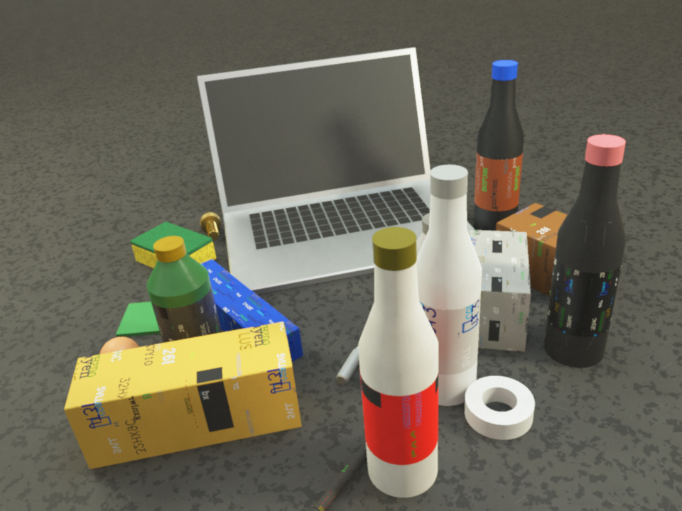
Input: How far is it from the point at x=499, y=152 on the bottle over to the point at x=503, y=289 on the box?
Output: Around 245 mm
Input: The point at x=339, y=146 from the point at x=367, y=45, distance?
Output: Around 1066 mm
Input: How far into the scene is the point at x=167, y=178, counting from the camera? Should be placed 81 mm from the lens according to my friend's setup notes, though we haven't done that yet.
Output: Around 1119 mm
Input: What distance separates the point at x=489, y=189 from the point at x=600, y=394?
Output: Around 326 mm
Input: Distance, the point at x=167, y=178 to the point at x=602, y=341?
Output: Around 806 mm
